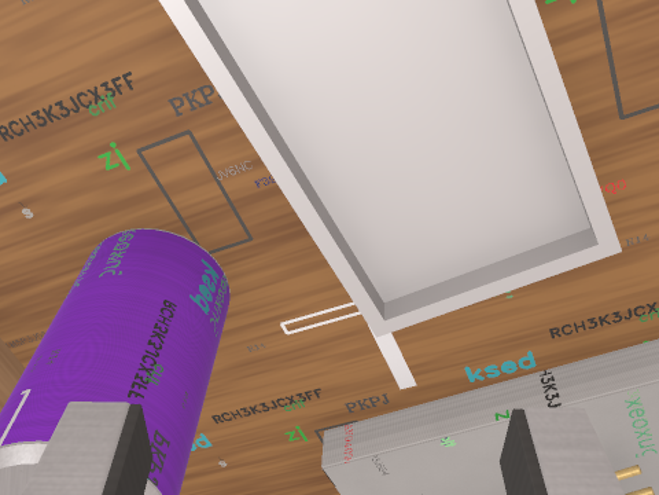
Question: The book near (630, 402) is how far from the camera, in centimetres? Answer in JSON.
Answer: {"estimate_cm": 31.4}

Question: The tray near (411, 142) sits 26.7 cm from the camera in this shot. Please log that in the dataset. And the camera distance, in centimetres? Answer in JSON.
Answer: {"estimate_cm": 26.7}

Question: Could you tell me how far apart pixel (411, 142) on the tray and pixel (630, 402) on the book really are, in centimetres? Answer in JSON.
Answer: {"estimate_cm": 16.1}

